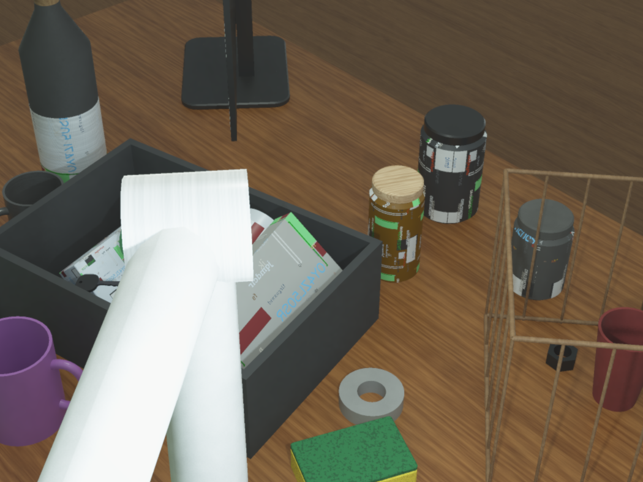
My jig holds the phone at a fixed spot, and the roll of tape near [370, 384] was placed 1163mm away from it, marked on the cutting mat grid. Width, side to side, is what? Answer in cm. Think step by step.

Depth: about 116.3 cm (as stated)
Endpoints: (338, 396), (403, 396)
Span in the image = 403 - 338 = 65 px
Focal length: about 1060 px
Real span = depth * span in the image / focal length = 116.3 * 65 / 1060 = 7.1 cm
